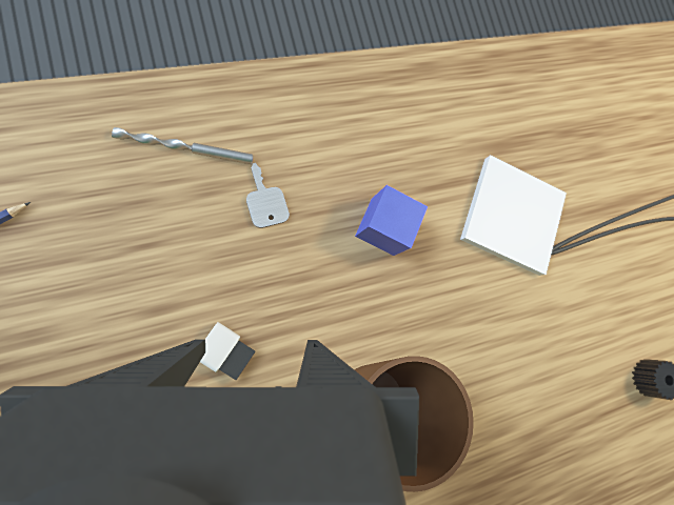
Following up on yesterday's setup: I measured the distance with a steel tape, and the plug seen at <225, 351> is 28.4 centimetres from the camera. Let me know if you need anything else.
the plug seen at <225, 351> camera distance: 28.4 centimetres
